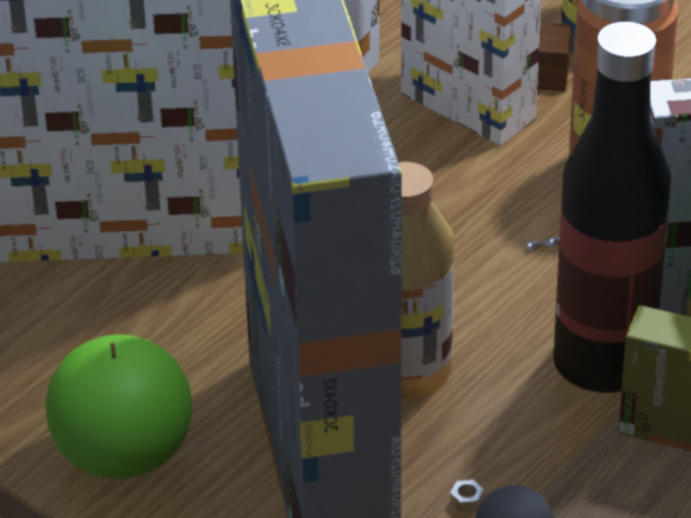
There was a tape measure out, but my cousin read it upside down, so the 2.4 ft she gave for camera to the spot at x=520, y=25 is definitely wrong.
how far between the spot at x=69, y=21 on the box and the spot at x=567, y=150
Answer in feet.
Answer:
around 1.2 ft
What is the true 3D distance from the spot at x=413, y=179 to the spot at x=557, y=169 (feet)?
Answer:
around 0.8 ft
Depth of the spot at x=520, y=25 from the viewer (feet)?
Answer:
around 5.3 ft
